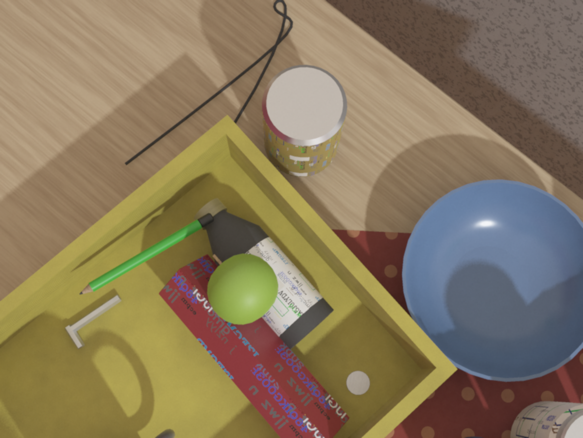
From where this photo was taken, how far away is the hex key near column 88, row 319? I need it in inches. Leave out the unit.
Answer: 28.6
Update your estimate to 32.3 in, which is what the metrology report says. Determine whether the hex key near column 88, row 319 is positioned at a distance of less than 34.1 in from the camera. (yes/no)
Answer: Yes
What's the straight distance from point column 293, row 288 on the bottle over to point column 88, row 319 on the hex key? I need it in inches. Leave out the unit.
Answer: 8.8
